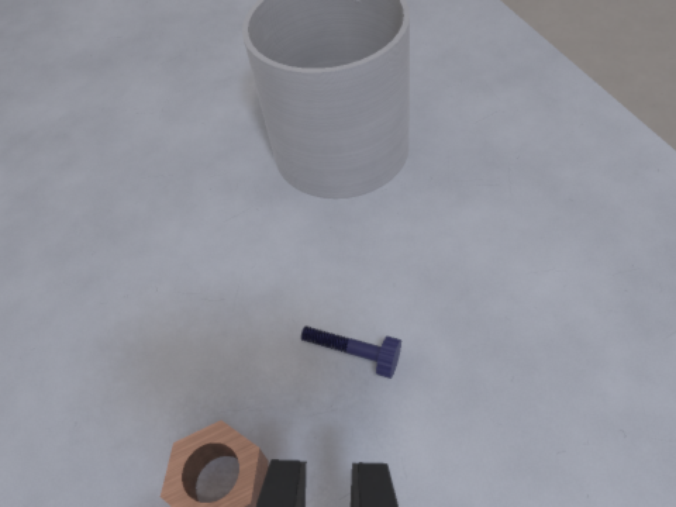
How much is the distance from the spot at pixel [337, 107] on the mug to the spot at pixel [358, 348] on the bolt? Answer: 0.121 m
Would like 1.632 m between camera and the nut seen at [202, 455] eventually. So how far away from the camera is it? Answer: 0.256 m
